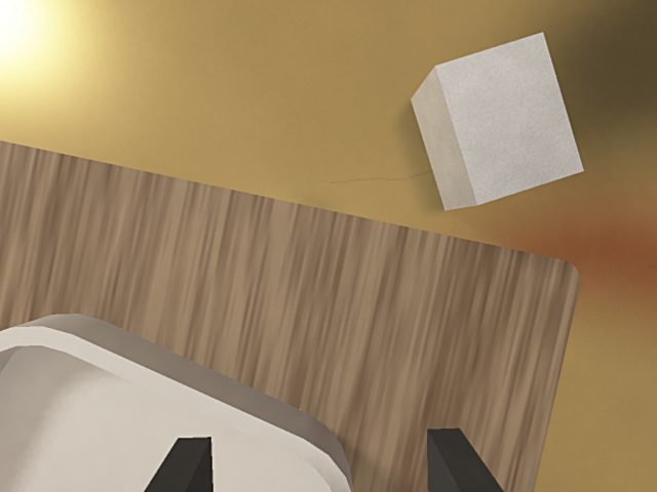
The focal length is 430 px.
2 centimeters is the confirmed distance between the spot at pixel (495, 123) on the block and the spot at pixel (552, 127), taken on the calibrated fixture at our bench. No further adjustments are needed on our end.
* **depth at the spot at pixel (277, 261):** 18 centimeters
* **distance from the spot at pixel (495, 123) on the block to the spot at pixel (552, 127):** 2 centimeters
